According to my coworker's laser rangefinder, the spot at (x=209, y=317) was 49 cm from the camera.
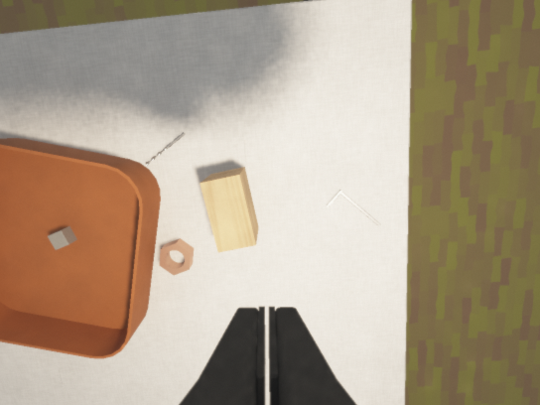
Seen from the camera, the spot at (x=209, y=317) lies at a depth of 49 cm.
